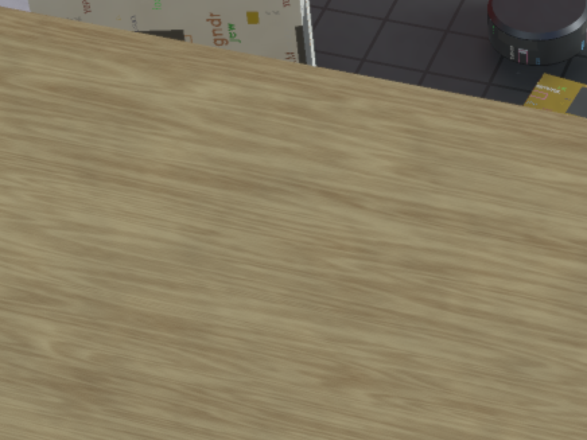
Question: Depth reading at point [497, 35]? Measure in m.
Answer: 1.88 meters.

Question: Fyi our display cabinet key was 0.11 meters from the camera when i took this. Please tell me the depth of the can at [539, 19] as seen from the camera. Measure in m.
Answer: 1.87 meters.

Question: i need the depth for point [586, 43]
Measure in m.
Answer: 1.89 meters.

